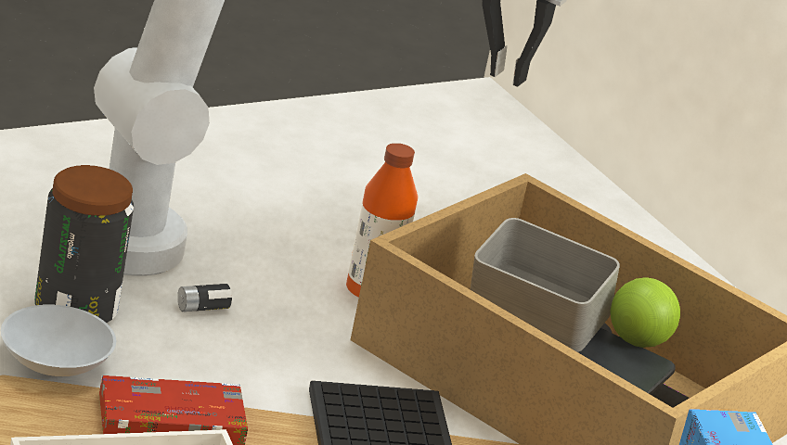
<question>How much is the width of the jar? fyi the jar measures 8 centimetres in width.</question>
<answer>8 centimetres.</answer>
